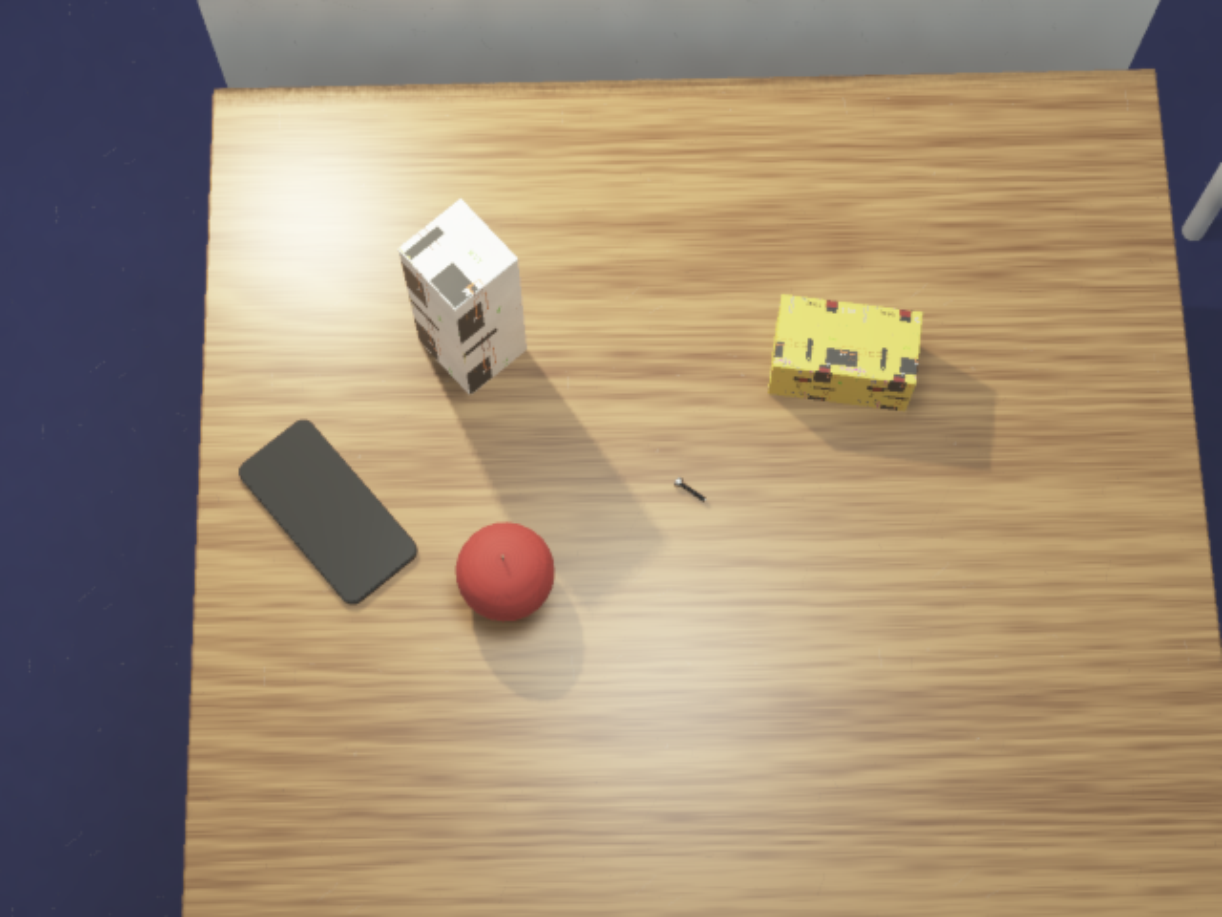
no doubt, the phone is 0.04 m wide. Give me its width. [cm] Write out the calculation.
True size = 4.0 cm (as stated)
Answer: 4.0 cm
